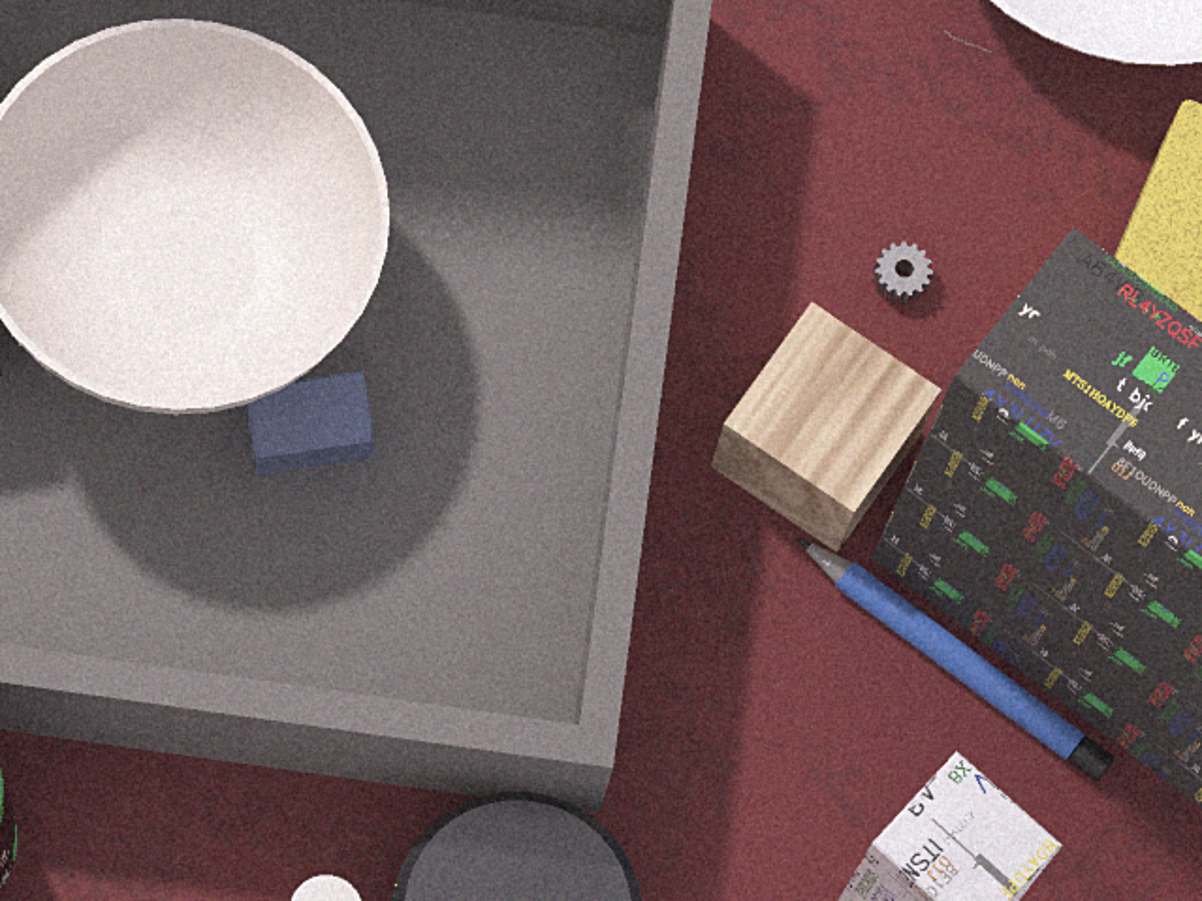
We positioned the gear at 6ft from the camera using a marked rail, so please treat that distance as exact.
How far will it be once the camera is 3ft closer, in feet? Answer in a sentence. It works out to 3ft.
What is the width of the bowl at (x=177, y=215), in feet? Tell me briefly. 0.5ft
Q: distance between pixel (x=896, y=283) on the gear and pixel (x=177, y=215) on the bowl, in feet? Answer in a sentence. I get 0.9ft.
